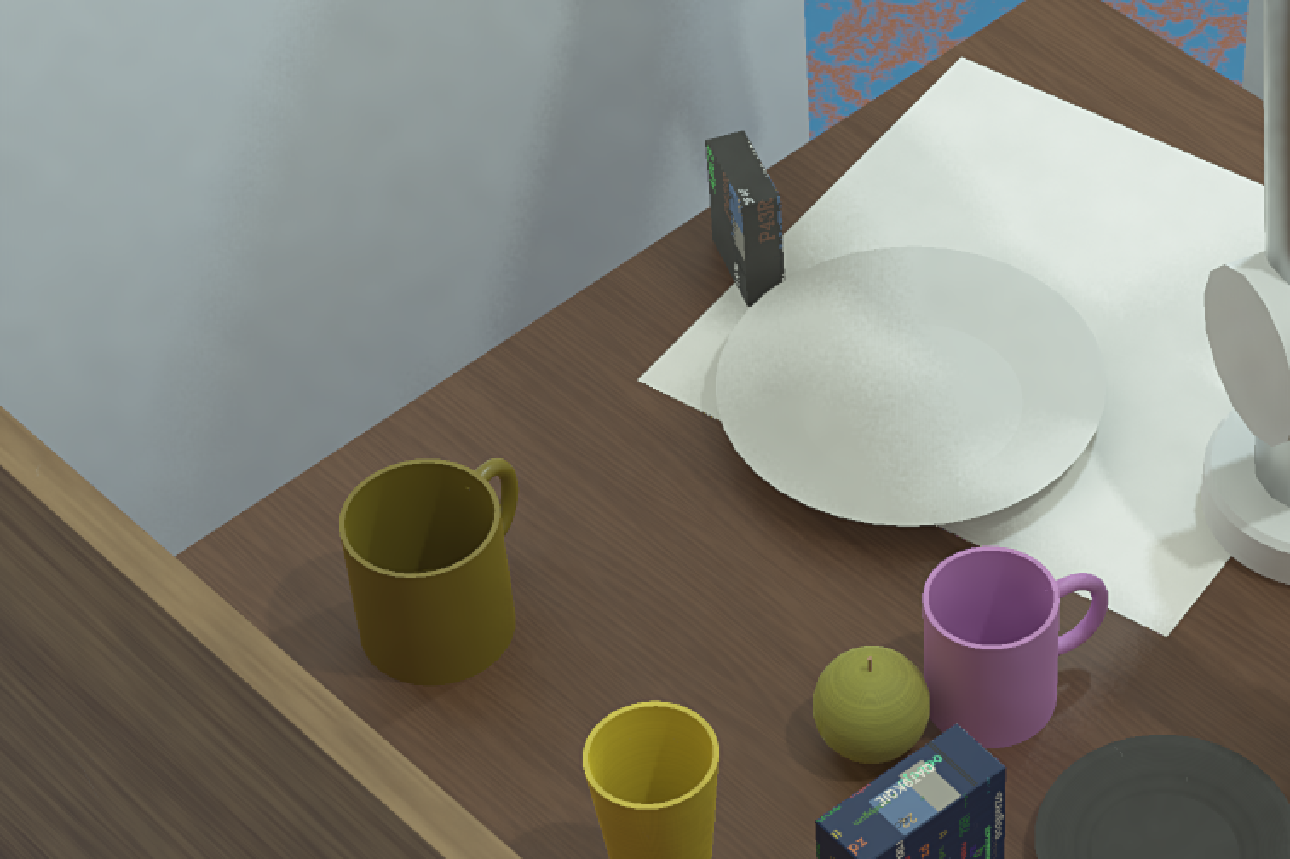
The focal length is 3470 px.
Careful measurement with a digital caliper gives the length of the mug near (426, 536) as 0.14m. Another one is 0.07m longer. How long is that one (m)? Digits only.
0.21
